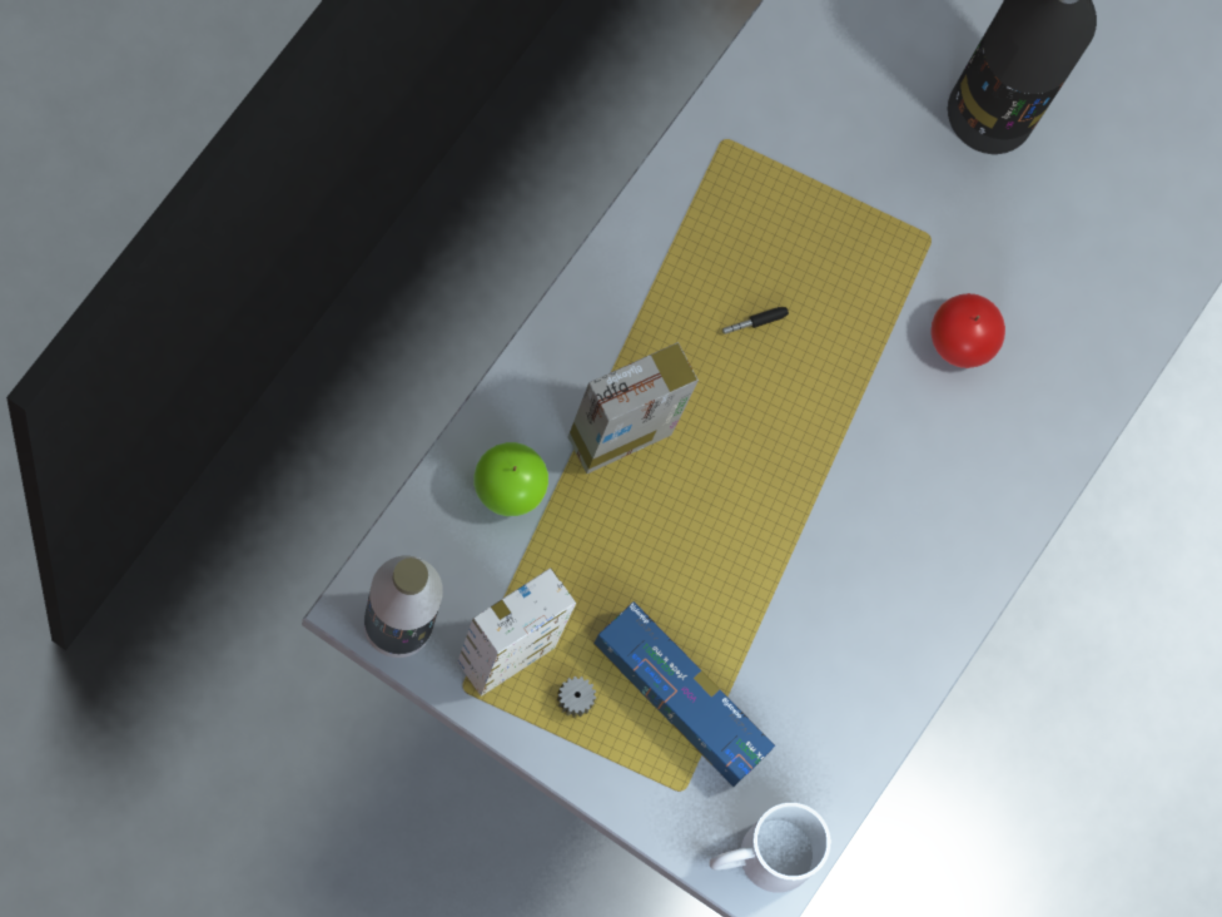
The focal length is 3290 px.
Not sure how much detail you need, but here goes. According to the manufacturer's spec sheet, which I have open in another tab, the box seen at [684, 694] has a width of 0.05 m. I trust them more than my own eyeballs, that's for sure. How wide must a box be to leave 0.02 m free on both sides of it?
0.09 m
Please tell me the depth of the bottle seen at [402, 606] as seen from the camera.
2.66 m
